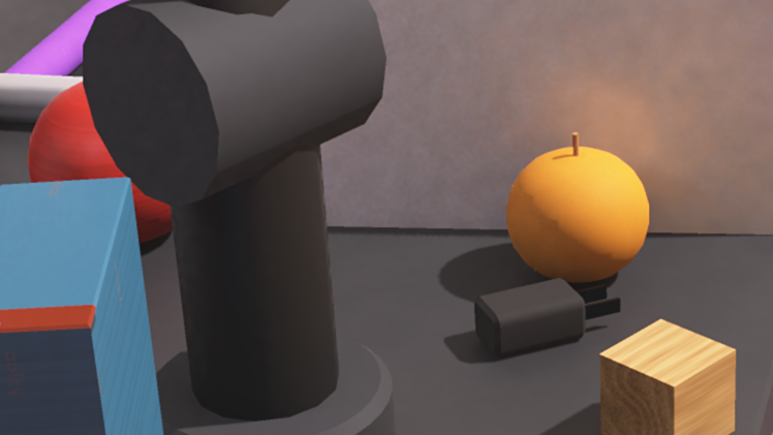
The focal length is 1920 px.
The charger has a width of 1 inch.
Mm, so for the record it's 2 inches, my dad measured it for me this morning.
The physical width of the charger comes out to 2 inches.
